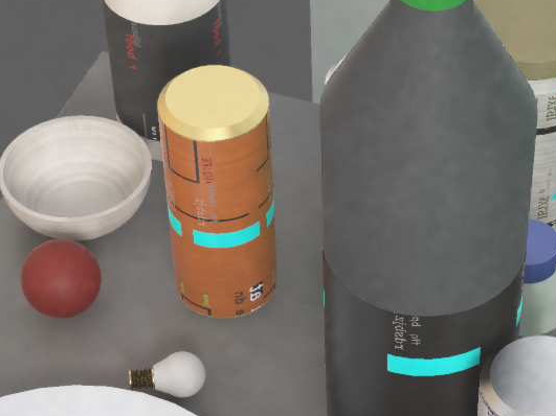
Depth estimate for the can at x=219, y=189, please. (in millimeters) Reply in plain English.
Looks like 965 millimeters.
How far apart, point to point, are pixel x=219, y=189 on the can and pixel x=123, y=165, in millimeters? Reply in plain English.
approx 146 millimeters
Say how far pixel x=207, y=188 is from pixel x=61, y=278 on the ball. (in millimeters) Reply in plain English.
~99 millimeters
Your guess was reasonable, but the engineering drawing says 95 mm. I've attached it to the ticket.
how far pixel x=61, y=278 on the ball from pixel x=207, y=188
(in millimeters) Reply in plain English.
Straight line: 95 millimeters.
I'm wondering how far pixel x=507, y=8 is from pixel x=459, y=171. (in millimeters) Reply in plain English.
Straight line: 219 millimeters.
